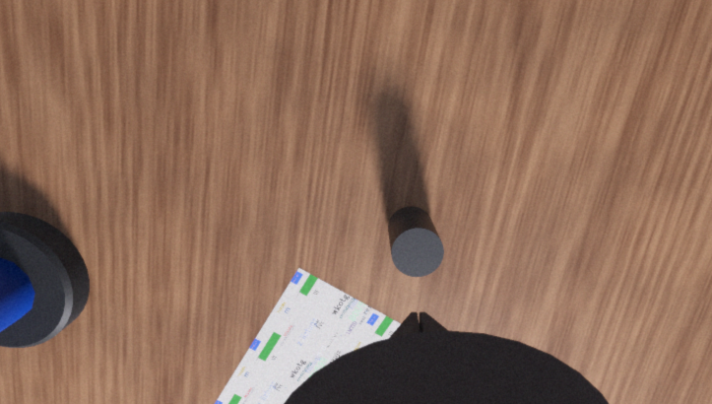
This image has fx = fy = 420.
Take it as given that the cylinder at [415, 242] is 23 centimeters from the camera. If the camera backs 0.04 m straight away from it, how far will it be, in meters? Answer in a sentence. That comes to 0.27 m.
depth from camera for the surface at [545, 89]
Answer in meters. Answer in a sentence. Measured from the camera, the surface at [545, 89] is 0.246 m away.
